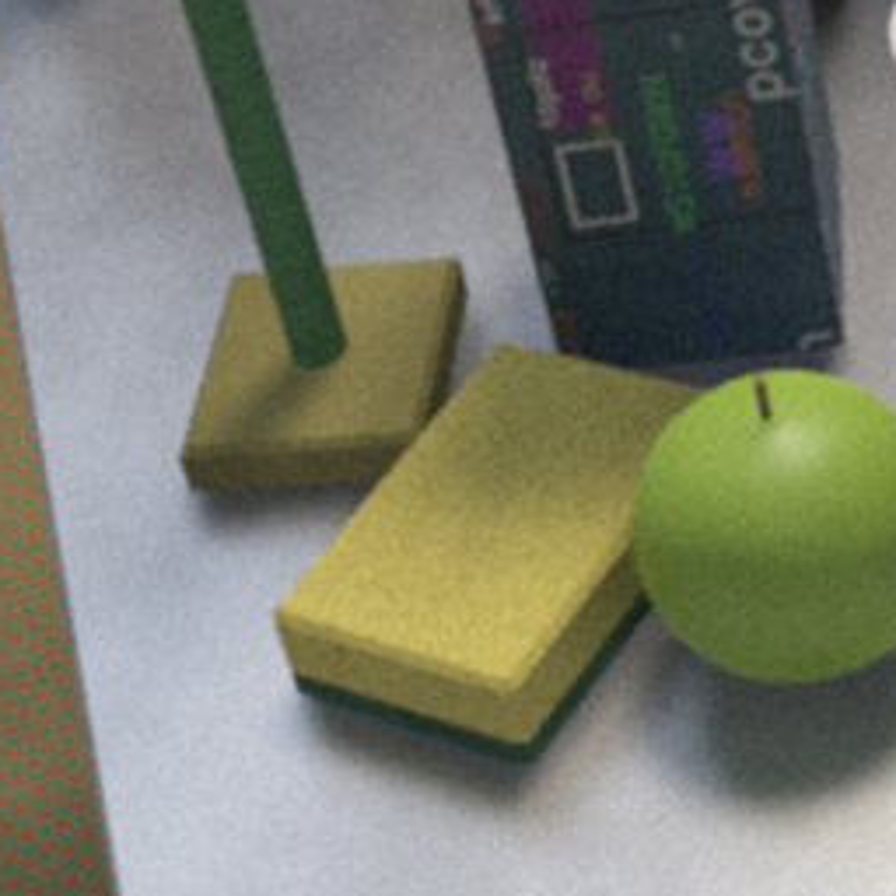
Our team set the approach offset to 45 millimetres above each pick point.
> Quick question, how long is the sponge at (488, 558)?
99 millimetres.
